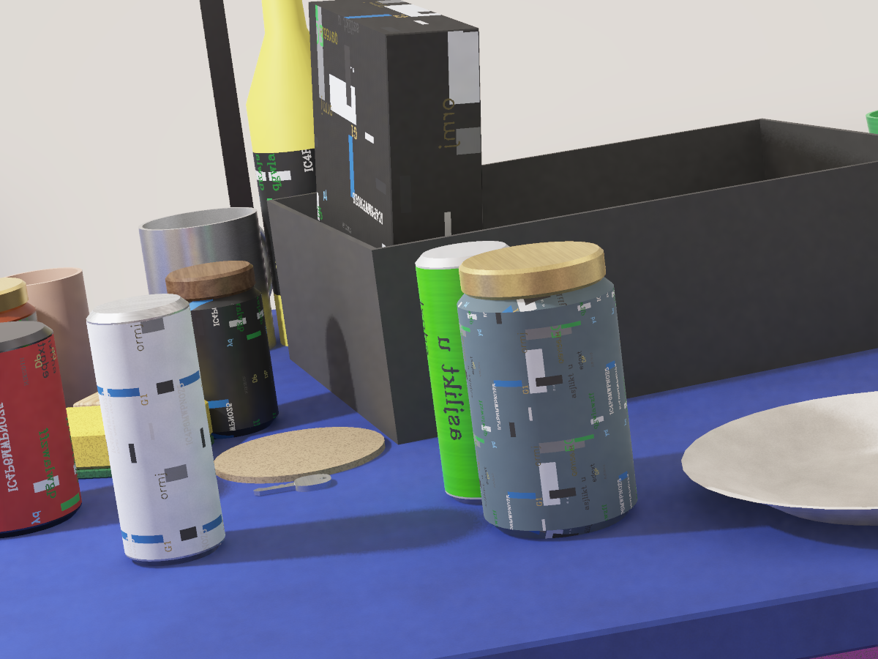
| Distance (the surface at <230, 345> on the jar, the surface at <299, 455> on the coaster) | 103 millimeters |
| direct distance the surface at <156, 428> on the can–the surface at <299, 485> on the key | 144 millimeters |
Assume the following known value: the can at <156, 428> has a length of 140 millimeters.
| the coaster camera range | 1217 millimeters |
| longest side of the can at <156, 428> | 140 millimeters |
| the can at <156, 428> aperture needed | 53 millimeters |
